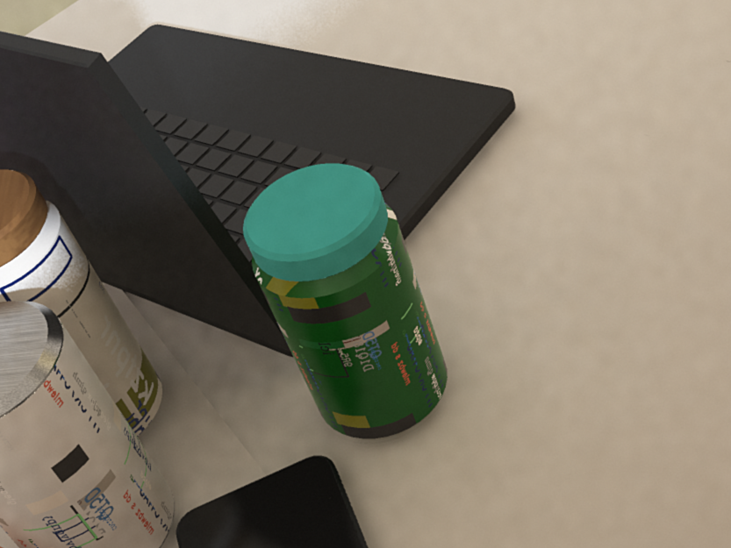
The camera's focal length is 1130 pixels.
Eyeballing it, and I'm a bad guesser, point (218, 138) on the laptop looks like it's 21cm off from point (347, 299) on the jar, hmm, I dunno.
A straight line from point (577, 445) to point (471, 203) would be 17cm long.
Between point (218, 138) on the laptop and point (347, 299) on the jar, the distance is 28cm.
